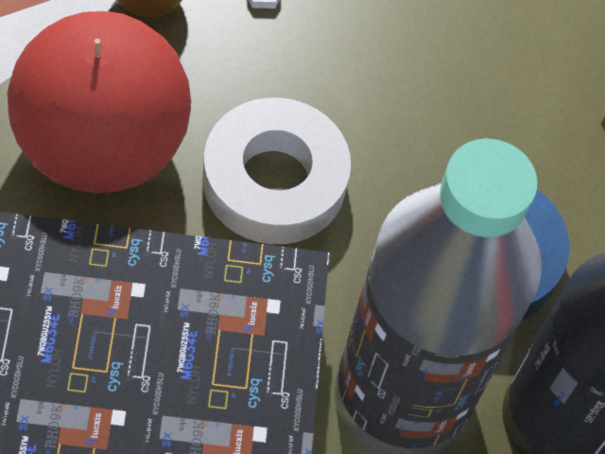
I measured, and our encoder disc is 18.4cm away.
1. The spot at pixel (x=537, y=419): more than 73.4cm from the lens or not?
No
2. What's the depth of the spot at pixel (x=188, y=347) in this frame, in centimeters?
63
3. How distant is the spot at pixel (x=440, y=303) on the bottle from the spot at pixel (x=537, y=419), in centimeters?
12
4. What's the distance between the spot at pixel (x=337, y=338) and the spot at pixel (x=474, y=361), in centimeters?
12.5
